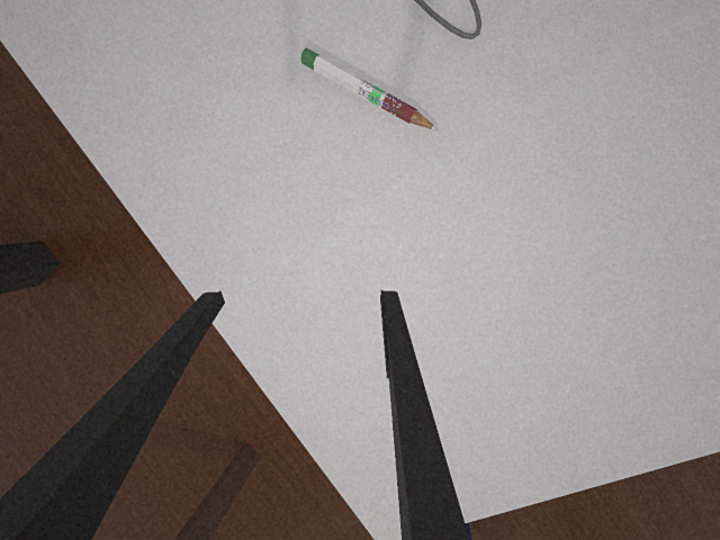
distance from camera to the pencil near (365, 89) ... 20cm
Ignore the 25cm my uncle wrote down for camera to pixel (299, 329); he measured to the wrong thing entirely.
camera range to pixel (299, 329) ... 27cm
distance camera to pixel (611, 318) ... 21cm
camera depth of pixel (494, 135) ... 20cm
